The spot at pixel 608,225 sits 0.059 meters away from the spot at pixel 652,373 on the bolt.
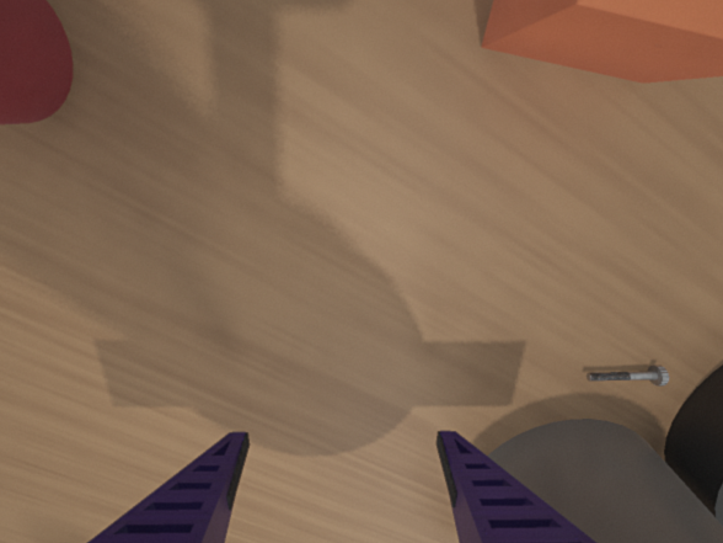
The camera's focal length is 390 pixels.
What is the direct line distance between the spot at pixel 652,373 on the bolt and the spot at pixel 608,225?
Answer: 0.059 meters
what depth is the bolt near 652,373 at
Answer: 0.135 meters
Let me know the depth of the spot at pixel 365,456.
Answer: 0.151 meters
